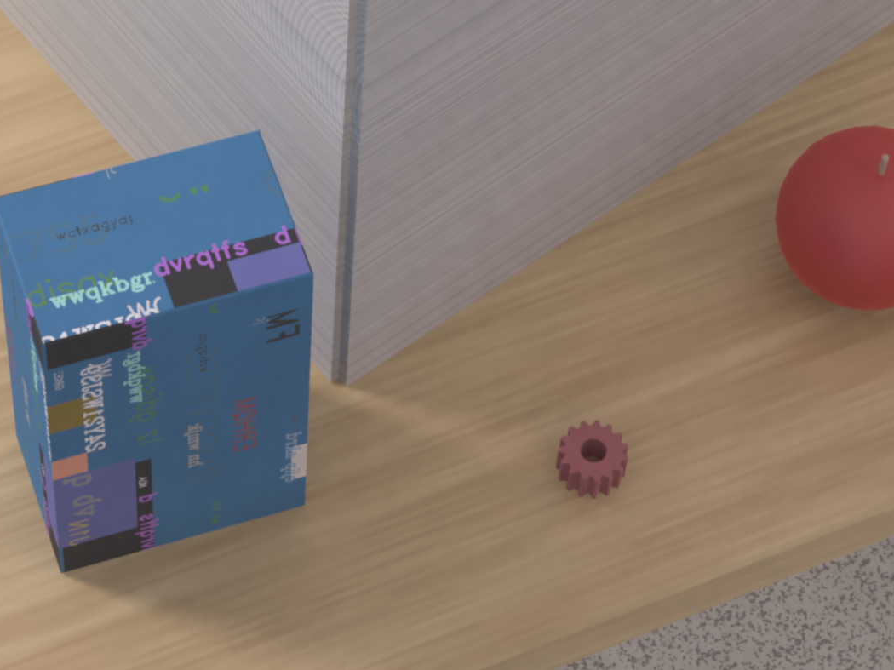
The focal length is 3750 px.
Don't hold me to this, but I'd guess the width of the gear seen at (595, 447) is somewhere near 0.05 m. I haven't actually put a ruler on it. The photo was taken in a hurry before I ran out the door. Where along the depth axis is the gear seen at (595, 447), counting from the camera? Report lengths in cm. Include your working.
True size ~ 2.5 cm
Endpoints: (557, 452), (626, 466)
Apparent size = sqrt((626 - 557)**2 + (466 - 452)**2) = 70 px
Depth = focal length * true size / apparent size = 3750 * 2.5 / 70 = 133.9 cm
